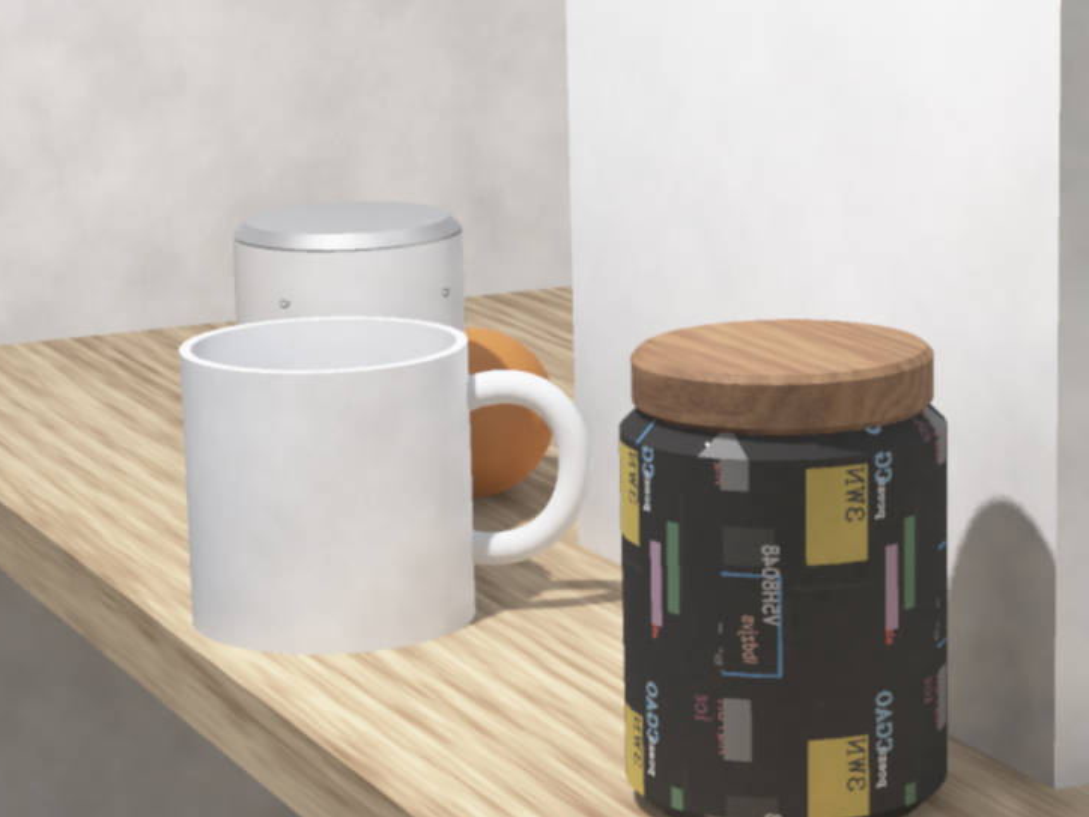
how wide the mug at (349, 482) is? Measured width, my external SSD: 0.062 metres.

0.122 metres

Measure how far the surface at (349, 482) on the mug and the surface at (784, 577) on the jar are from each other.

0.218 metres

